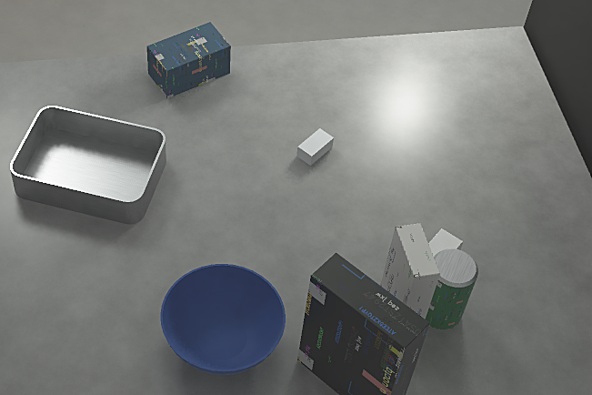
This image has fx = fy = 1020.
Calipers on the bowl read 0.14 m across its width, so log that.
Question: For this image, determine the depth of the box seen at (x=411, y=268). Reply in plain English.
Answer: The box seen at (x=411, y=268) has a depth from the camera of 1.12 m.

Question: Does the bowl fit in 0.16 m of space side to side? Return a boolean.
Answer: True

